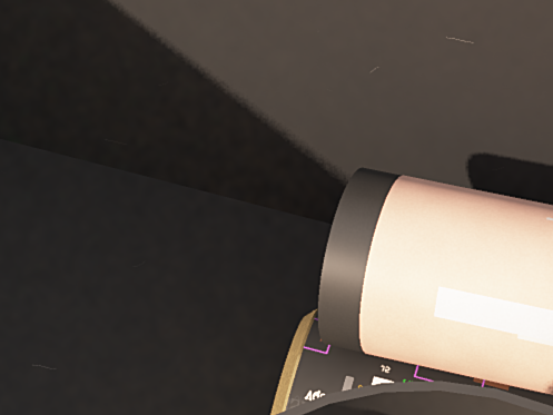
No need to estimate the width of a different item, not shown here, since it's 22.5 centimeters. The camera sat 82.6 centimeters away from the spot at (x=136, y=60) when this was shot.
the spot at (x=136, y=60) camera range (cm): 82.6
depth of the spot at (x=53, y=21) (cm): 81.9
